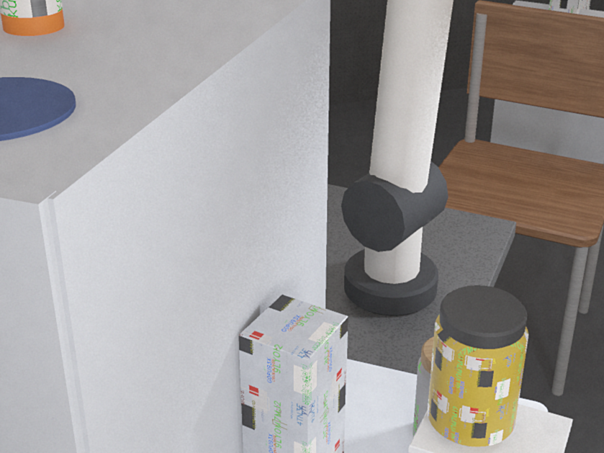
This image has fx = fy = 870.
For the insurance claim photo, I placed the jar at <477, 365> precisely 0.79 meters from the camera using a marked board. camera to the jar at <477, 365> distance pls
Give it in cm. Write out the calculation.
Distance: about 79.0 cm (from the question)
No estimate is needed, so the answer is 79.0 cm.
